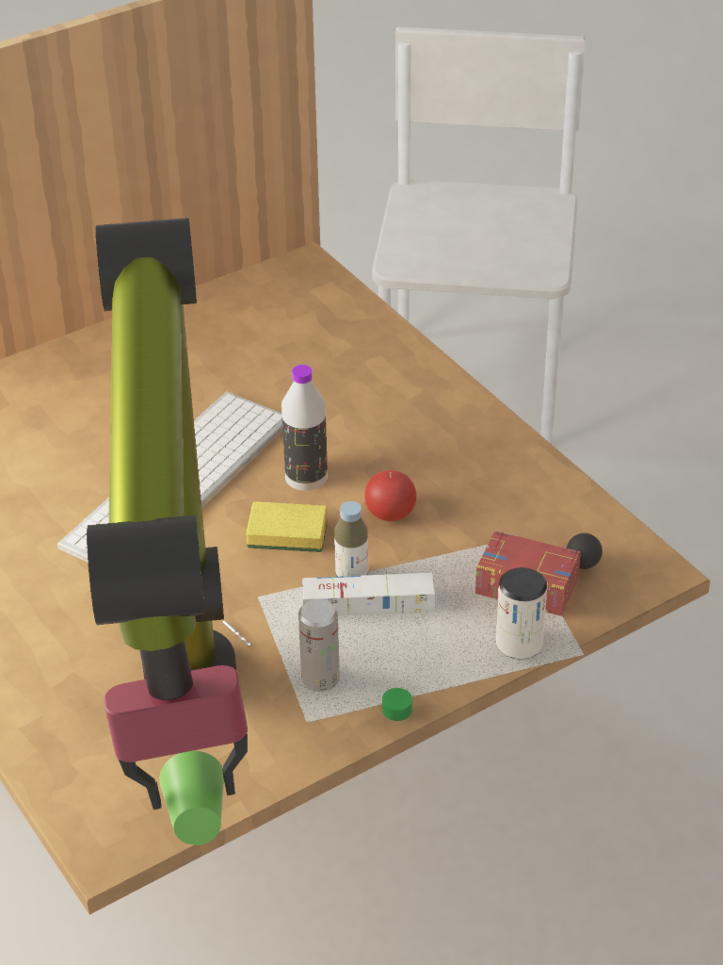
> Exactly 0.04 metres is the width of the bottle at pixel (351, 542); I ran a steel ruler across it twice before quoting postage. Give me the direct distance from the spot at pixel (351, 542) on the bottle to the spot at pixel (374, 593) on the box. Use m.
0.07
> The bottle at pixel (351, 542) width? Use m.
0.04
